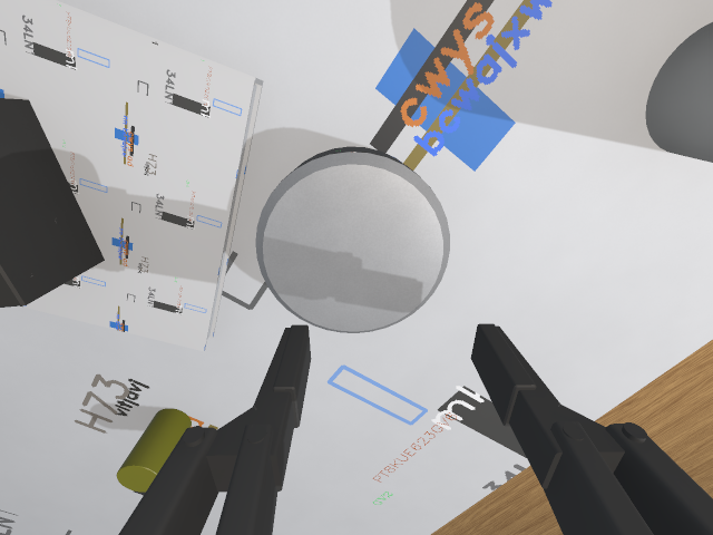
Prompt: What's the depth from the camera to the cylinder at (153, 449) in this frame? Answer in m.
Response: Depth: 0.19 meters.

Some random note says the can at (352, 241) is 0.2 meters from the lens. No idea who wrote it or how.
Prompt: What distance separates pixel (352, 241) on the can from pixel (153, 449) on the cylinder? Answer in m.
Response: Somewhere around 0.18 meters.

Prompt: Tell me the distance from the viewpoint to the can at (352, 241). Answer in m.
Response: I'd estimate 0.13 meters.

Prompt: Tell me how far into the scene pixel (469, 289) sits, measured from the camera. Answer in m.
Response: About 0.18 meters from the camera.

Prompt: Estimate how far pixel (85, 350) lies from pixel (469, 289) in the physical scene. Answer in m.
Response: Just about 0.24 meters.

